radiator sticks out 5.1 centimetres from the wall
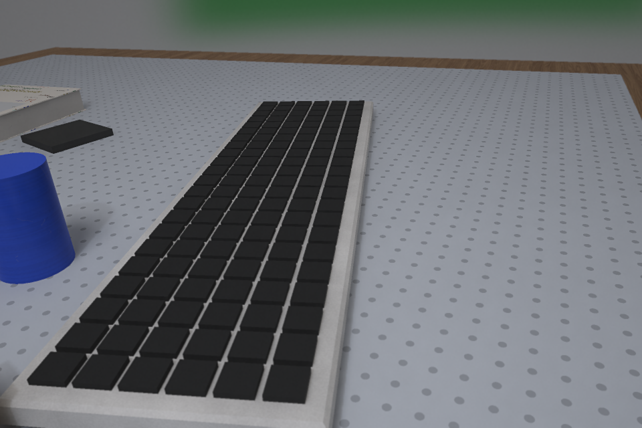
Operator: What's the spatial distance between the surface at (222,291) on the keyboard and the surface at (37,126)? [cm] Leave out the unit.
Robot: 44.2
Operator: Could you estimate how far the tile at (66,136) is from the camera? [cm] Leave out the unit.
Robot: 51.8
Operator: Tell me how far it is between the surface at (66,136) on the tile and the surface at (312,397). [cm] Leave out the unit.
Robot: 43.8
